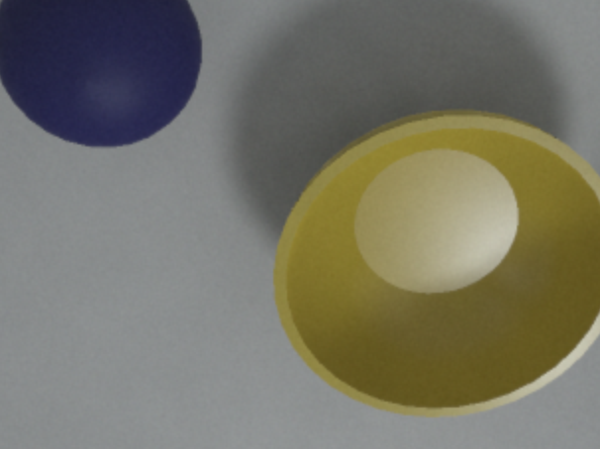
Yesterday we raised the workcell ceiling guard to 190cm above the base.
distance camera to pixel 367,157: 23.1cm.
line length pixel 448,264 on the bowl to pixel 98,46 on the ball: 11.4cm.
